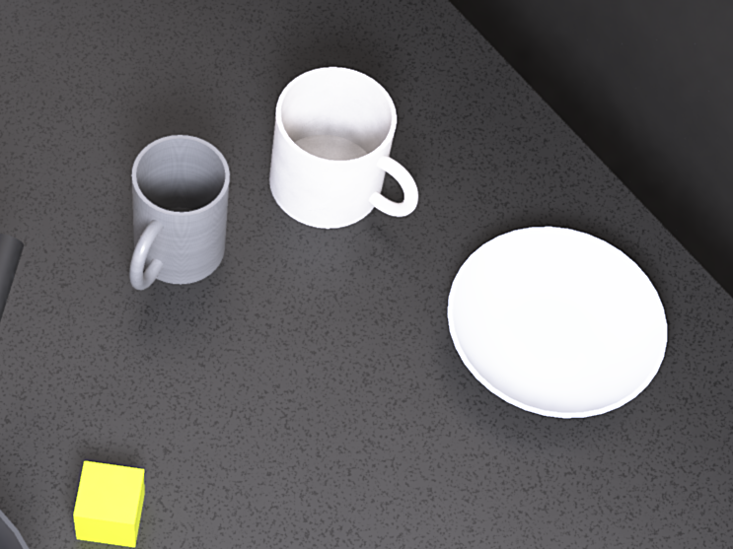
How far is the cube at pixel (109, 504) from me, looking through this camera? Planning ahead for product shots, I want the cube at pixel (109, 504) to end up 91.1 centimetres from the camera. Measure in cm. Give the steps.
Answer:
True size ≈ 4.4 cm
Edges: (77, 499), (141, 508)
Apparent size = sqrt((141 - 77)^2 + (508 - 499)^2) = 65 px
Focal length ≈ 1530 px
Depth = focal length * true size / apparent size = 1530 * 4.4 / 65 = 103.6 cm
